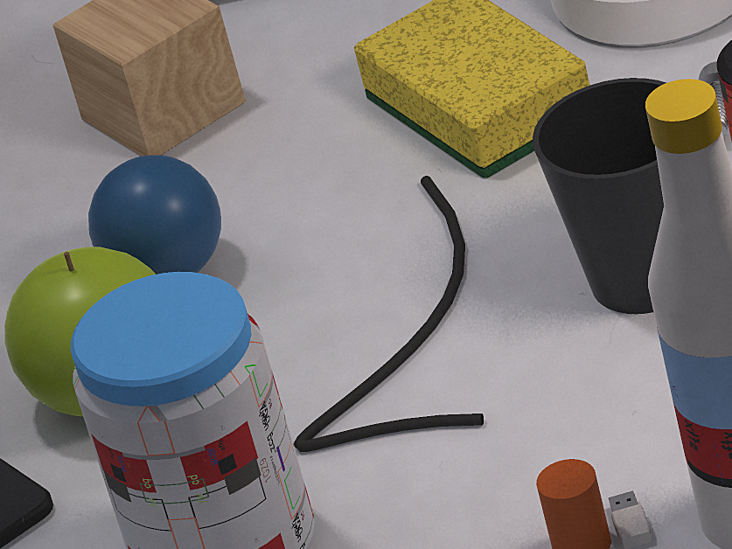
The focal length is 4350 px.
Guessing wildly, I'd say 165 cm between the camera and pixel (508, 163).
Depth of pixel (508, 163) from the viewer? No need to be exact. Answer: 221 cm
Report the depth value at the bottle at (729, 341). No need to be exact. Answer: 187 cm
